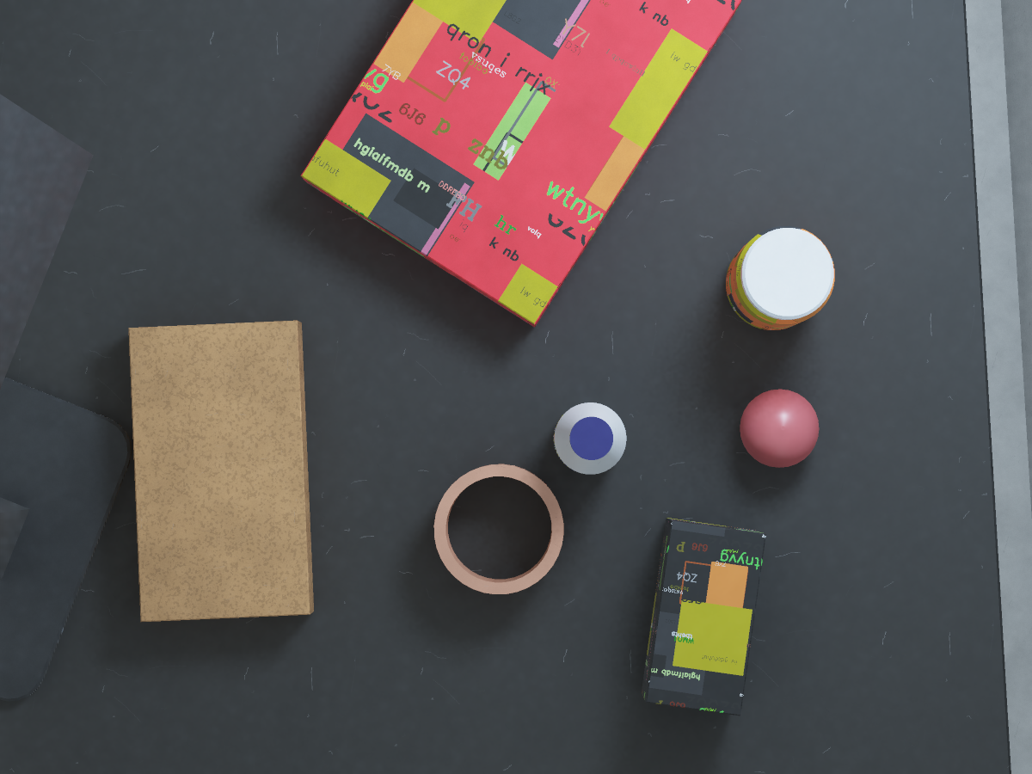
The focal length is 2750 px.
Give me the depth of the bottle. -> 6.2 ft
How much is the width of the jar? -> 0.2 ft
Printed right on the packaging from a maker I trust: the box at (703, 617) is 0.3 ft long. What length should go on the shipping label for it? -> 0.3 ft
